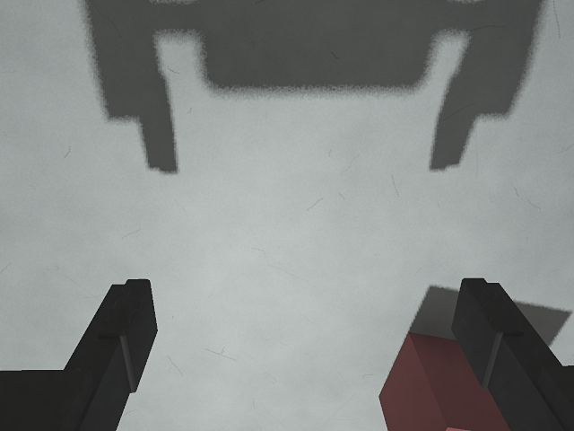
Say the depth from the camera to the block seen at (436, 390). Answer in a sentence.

It's 20.5 cm away.

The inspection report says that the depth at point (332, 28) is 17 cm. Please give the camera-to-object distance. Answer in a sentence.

The depth is 17 cm.

